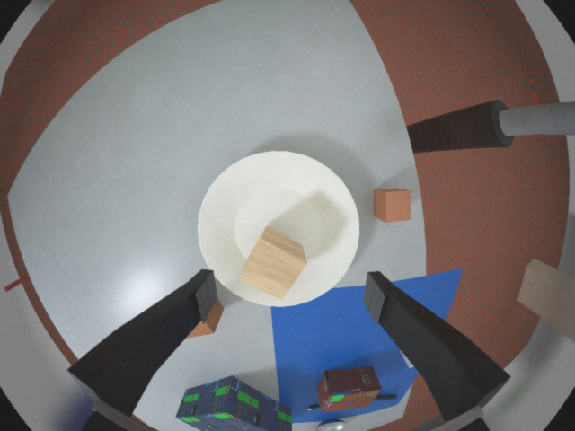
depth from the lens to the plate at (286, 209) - 9 inches
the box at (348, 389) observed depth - 10 inches
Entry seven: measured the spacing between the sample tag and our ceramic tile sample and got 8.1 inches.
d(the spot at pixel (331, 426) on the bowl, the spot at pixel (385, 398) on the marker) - 8 inches
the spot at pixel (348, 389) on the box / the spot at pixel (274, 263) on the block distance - 11 inches
